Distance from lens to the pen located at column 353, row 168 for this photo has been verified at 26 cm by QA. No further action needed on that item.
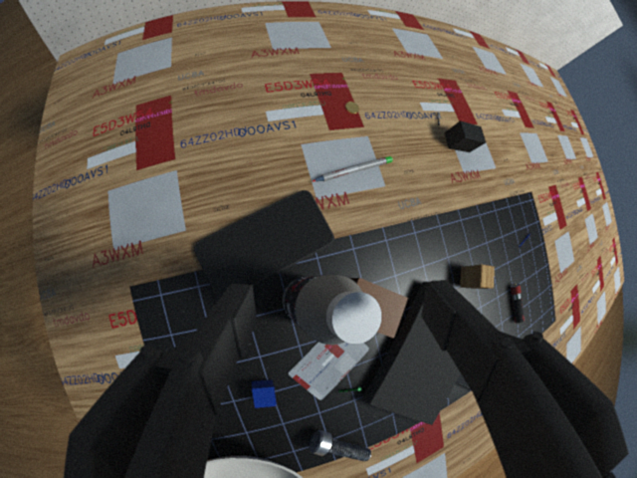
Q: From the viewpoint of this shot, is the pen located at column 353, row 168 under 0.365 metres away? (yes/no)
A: Yes.
